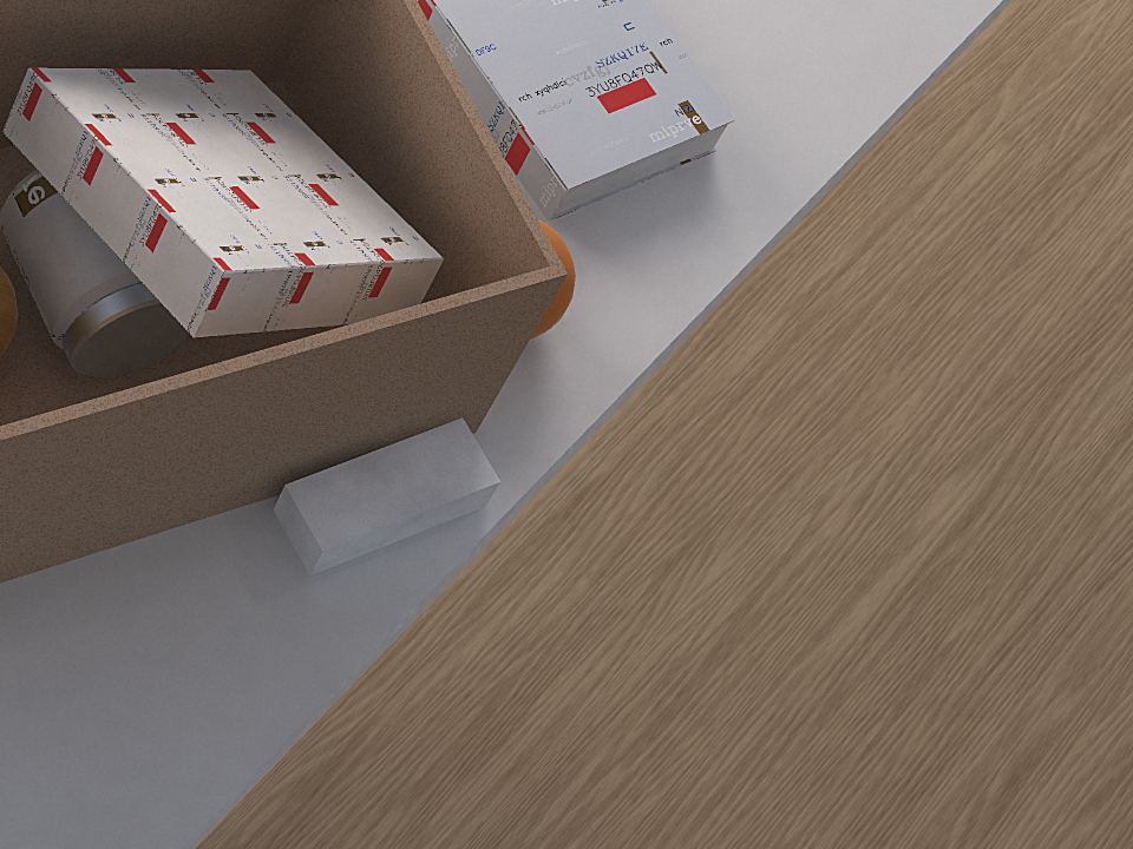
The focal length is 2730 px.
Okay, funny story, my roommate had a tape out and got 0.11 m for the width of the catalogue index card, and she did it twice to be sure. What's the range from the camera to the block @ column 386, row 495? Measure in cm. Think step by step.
Actual size ≈ 4.9 cm
Edge pixels: (370, 453), (403, 538)
Apparent size = √((403 - 370)² + (538 - 453)²) = 91 px
Depth = focal length · actual size / apparent size = 2730 · 4.9 / 91 = 147.0 cm
